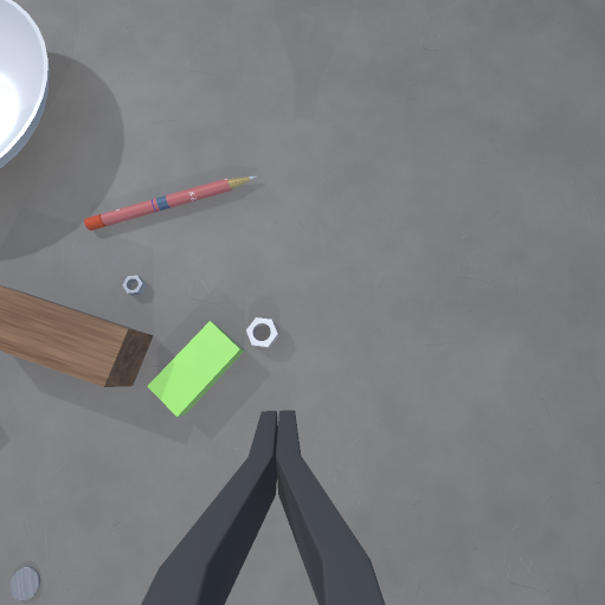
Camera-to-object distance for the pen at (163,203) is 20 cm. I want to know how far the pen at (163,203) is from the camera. 20 cm.
